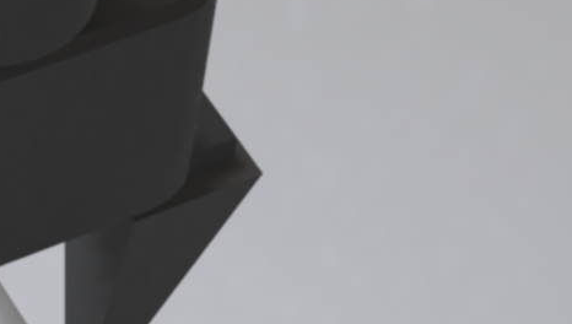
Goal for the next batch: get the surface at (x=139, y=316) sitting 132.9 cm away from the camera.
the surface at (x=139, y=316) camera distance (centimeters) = 64.1
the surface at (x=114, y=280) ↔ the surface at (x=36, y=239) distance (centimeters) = 4.5
